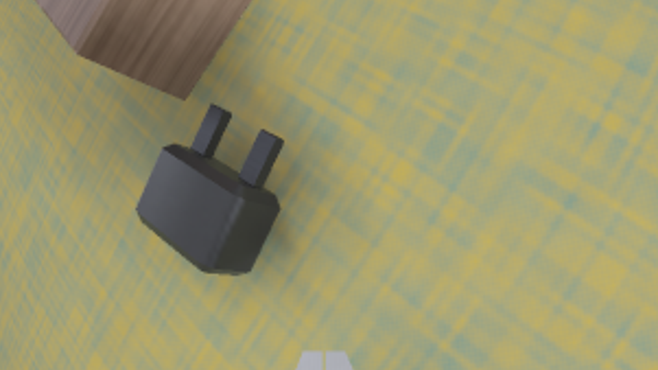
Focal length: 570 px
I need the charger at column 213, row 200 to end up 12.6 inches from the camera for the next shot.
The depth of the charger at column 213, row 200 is 5.7 inches.
